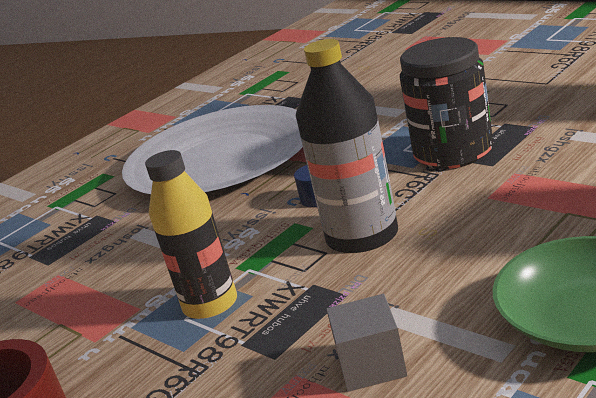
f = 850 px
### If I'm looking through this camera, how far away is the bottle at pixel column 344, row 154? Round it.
28 inches.

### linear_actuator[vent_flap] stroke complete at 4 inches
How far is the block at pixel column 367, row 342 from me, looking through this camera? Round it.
23 inches.

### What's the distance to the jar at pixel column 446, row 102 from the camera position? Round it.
33 inches.

